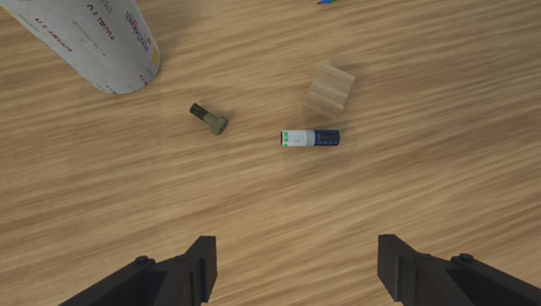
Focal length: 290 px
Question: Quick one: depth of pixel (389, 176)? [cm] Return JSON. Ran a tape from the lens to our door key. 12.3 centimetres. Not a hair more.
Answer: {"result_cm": 26.2}

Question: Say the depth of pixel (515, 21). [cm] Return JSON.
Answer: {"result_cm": 31.2}

